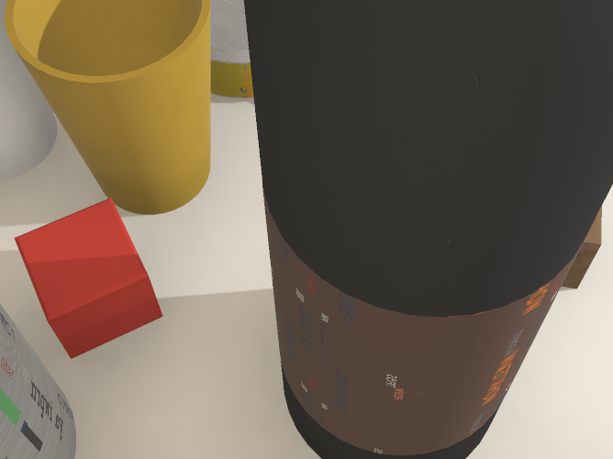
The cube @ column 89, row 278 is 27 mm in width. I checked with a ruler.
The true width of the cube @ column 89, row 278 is 27 mm.
